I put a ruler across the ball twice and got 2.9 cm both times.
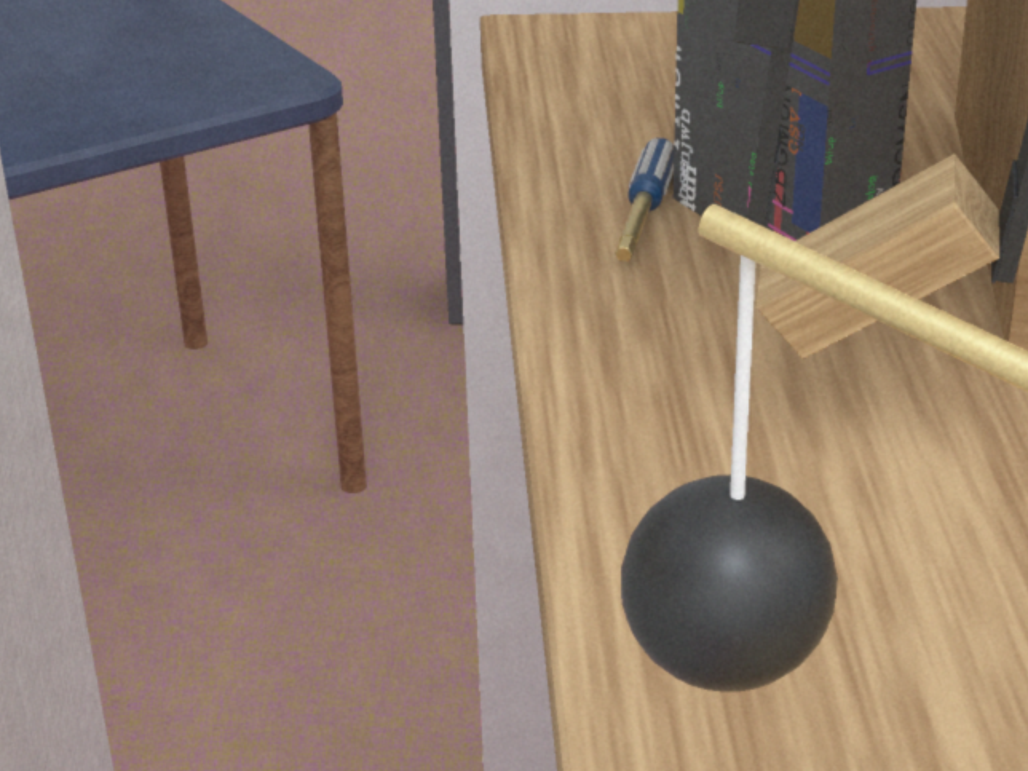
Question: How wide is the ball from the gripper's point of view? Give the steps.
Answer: True size = 2.9 cm (given)
So the width is 2.9 cm.
